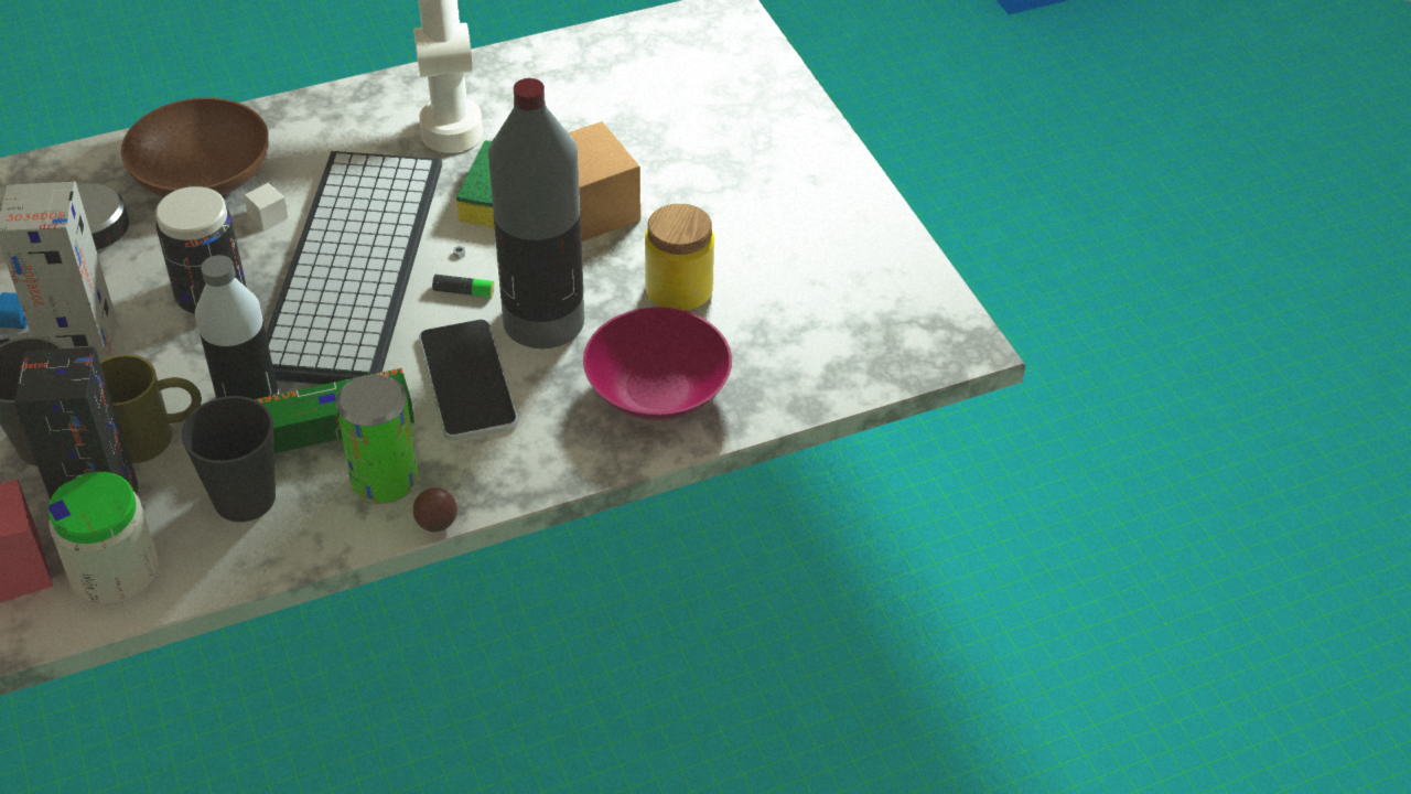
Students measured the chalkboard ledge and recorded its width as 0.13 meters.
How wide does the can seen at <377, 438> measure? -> 0.06 meters
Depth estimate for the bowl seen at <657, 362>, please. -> 1.98 meters
